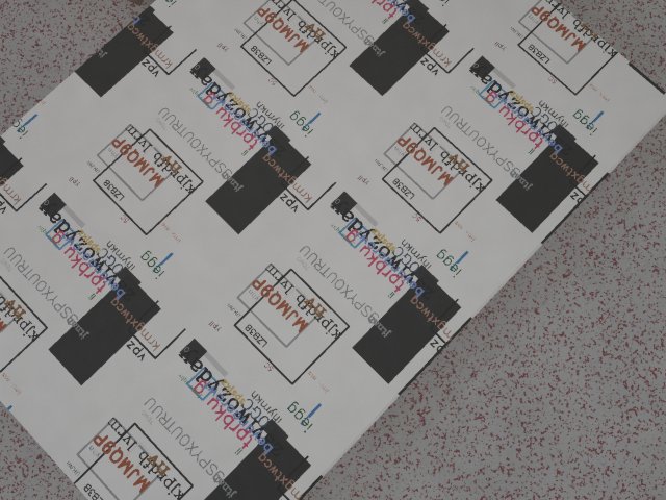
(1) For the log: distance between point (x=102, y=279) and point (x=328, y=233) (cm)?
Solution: 7.5
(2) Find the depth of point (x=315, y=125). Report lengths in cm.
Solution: 21.5
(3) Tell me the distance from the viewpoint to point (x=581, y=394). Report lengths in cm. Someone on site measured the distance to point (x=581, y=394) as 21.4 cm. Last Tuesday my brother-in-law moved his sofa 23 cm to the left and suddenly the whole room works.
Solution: 21.4
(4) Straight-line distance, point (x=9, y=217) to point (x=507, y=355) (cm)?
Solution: 17.3
